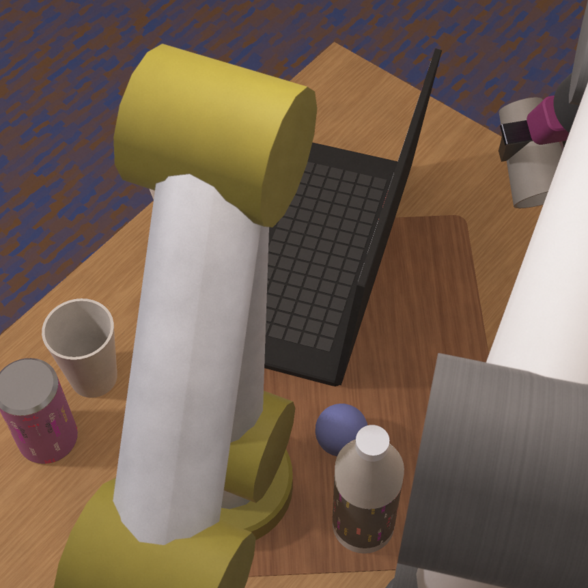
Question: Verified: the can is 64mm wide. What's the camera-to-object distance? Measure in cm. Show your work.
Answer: Real size = 6.4 cm (as stated)
Edge pixels: (7, 425), (65, 396)
Size in the image = sqrt((65 - 7)^2 + (425 - 396)^2) = 65 px
Focal length ≈ 1090 px
Depth = focal length * real size / size in the image = 1090 * 6.4 / 65 = 107.3 cm
